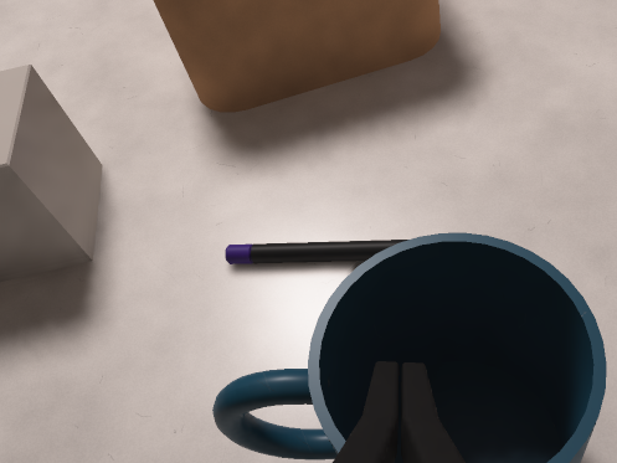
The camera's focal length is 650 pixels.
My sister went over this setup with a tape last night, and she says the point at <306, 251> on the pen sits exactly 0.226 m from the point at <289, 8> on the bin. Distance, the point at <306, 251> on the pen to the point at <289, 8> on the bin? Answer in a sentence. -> A straight line from the point at <306, 251> on the pen to the point at <289, 8> on the bin would be 0.226 m long.
